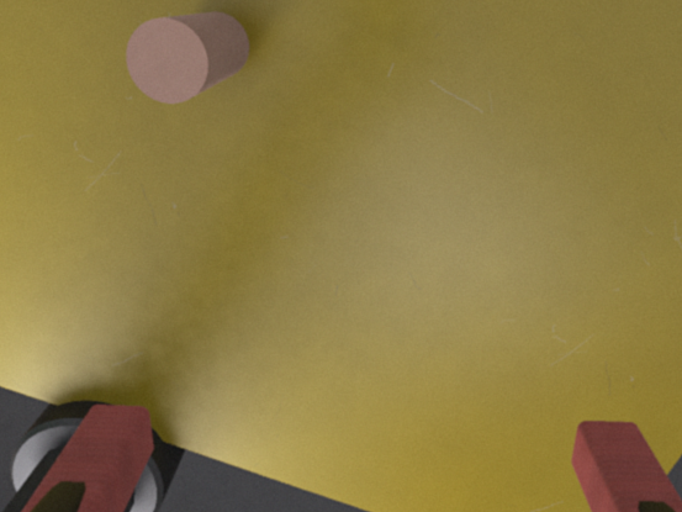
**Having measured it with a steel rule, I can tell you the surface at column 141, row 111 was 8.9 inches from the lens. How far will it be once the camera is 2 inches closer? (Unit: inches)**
6.9 inches

